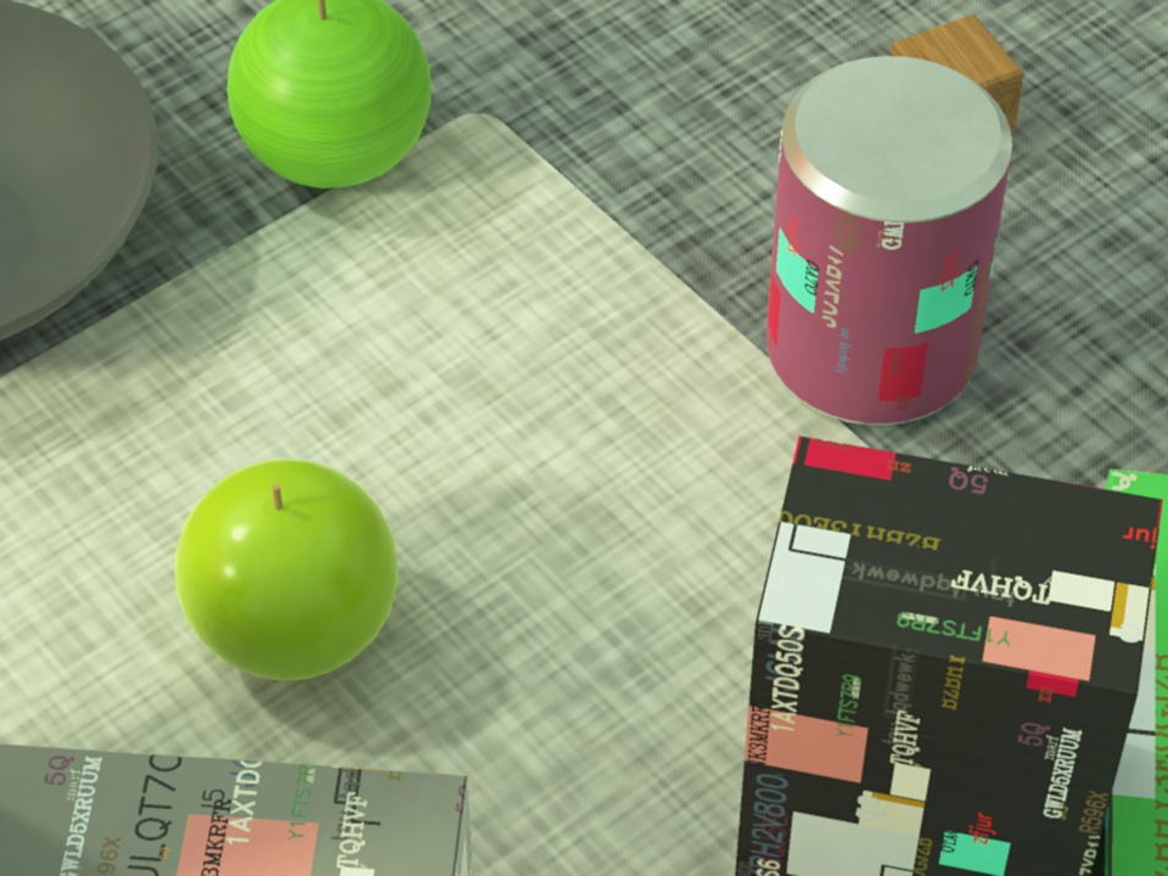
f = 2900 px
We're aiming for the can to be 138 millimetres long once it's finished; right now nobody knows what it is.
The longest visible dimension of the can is 126 millimetres.
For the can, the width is 72 millimetres.
